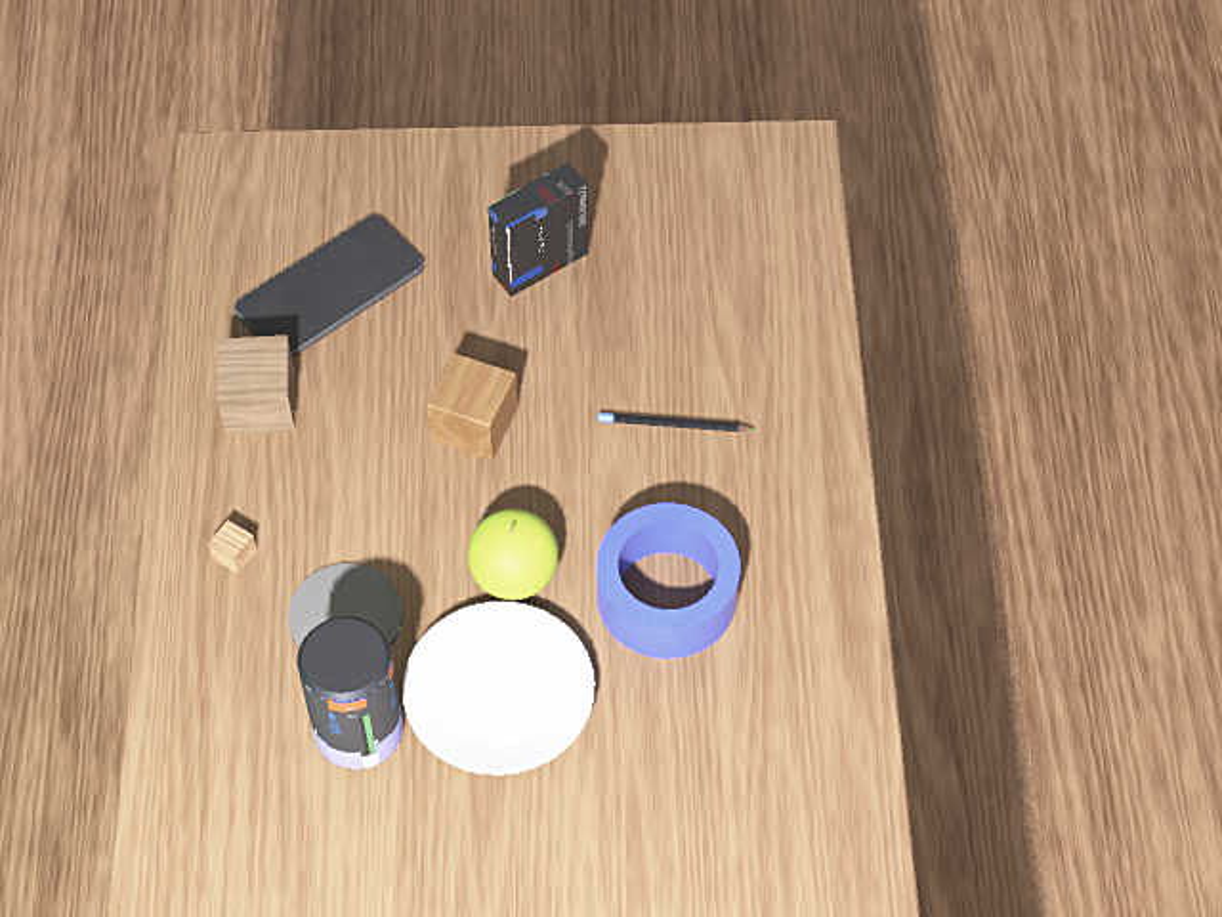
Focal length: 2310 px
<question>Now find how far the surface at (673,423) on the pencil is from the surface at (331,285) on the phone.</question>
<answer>0.31 meters</answer>
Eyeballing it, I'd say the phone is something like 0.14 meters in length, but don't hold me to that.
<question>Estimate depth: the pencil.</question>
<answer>1.85 meters</answer>
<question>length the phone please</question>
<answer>0.15 meters</answer>
